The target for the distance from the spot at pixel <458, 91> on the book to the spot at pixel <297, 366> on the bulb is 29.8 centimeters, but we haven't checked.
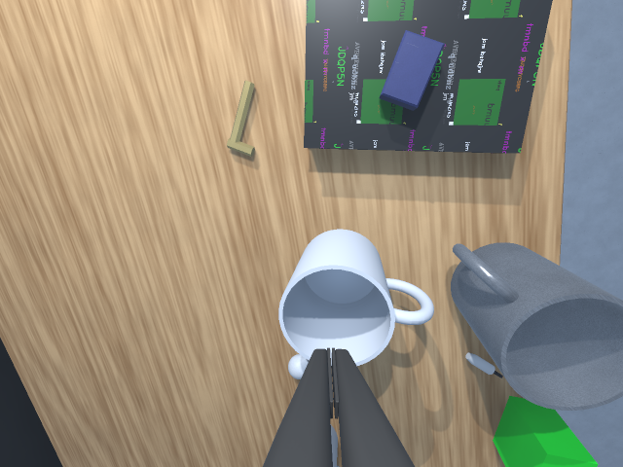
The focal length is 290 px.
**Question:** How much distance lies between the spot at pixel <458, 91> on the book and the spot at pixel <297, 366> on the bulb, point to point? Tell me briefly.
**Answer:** It's about 29.4 centimeters.

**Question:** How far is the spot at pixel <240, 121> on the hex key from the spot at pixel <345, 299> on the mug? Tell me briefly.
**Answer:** 20.1 centimeters

